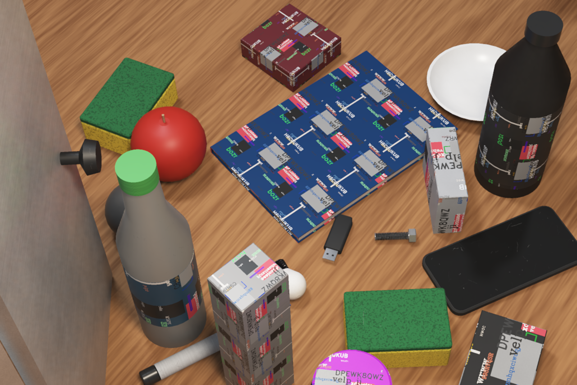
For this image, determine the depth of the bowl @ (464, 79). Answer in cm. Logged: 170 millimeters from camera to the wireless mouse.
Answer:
roughly 107cm
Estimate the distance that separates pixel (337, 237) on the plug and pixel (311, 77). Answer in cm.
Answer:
roughly 21.1cm
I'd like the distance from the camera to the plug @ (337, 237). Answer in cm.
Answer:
roughly 95.3cm
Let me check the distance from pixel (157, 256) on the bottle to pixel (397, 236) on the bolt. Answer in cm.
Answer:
roughly 26.6cm
